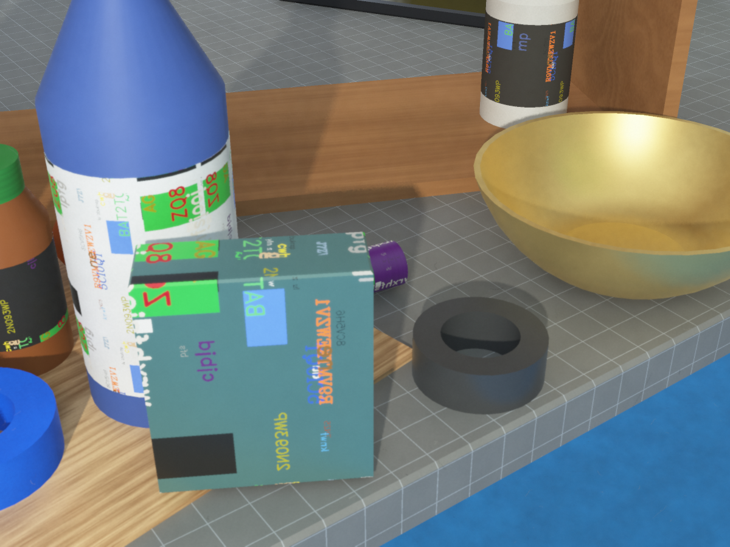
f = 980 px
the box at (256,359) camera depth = 31.5 centimetres.
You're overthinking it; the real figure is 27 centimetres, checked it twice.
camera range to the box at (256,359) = 27 centimetres.
